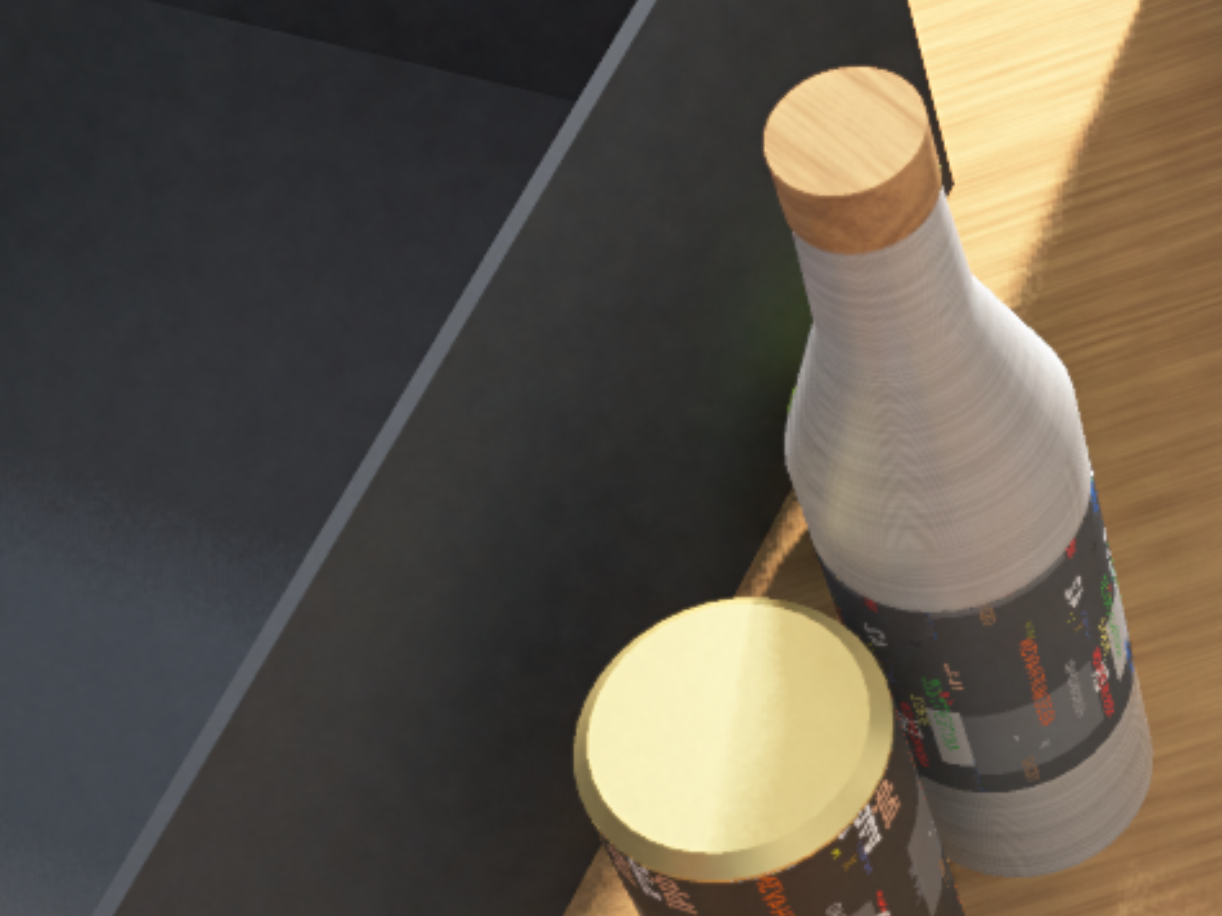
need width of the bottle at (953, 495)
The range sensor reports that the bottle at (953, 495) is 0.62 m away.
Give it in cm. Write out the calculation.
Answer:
Distance ≈ 62.0 cm (given)
Edges: (807, 518), (1079, 424)
Size in pixels = sqrt((1079 - 807)^2 + (518 - 424)^2) = 288 px
Focal length ≈ 3490 px
Physical size = distance * size in pixels / focal length = 62.0 * 288 / 3490 = 5.1 cm
